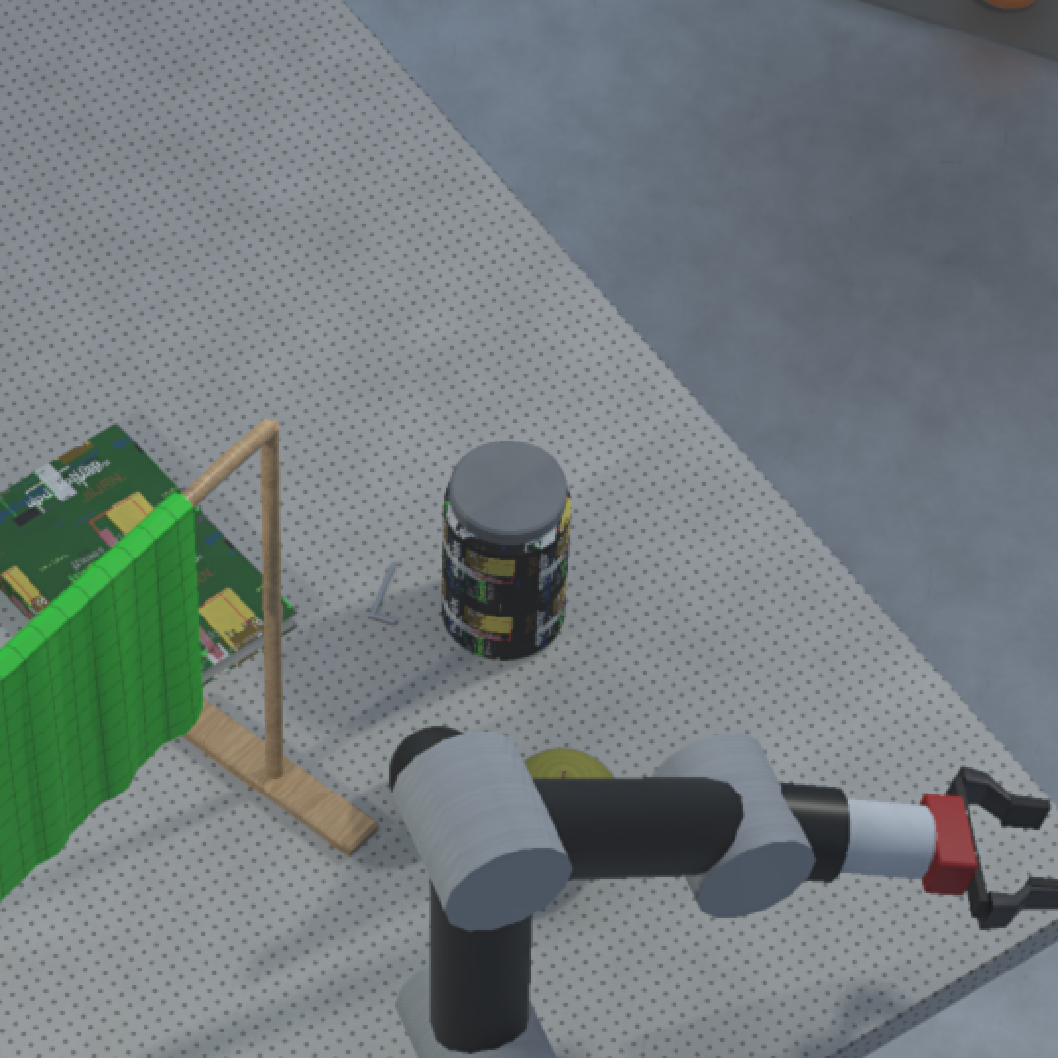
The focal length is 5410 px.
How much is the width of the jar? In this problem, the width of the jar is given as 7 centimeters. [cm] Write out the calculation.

True size ≈ 7.0 cm (your figure)
So the width is 7.0 cm.
